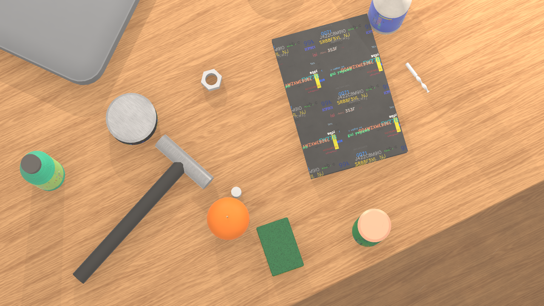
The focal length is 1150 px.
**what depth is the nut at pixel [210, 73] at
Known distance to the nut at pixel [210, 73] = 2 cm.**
Roughly 1.96 m. The 2 cm figure must have the wrong number or unit.

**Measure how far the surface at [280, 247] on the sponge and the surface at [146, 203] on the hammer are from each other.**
I get 0.23 m.

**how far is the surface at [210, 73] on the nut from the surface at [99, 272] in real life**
Around 0.38 m.

